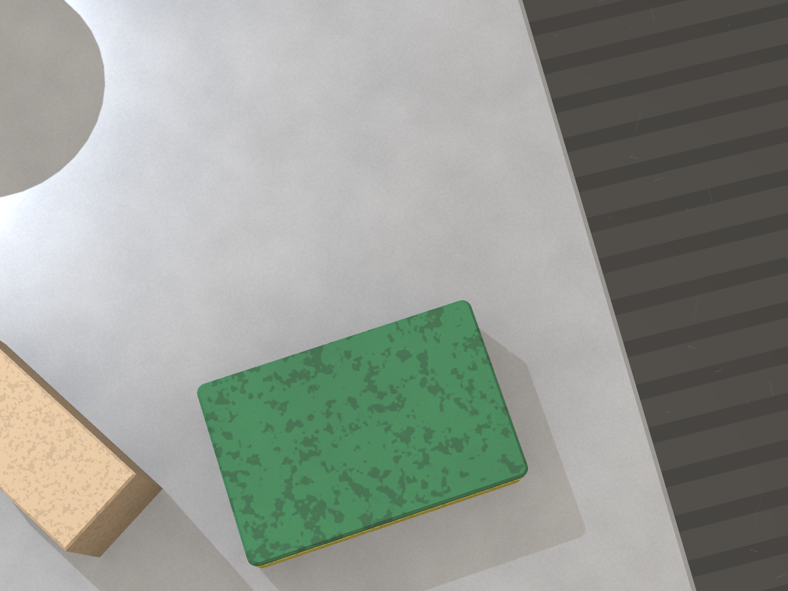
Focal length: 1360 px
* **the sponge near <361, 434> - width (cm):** 6.4
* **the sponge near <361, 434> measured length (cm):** 9.7
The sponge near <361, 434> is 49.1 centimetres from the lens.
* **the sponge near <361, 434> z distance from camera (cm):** 49.1
